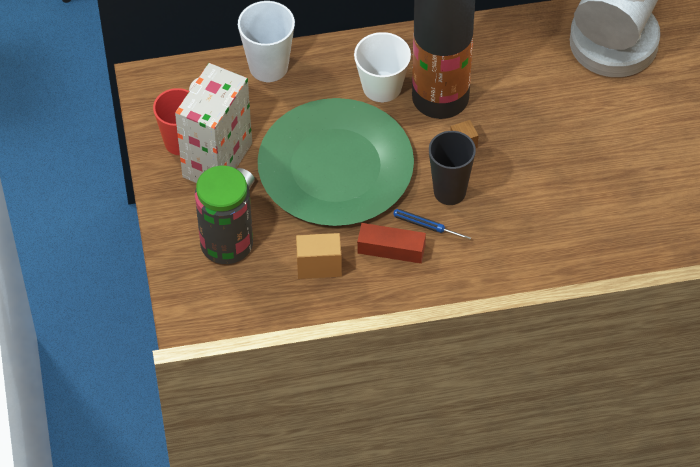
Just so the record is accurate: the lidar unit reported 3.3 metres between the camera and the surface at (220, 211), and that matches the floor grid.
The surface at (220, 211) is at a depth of 3.3 metres.
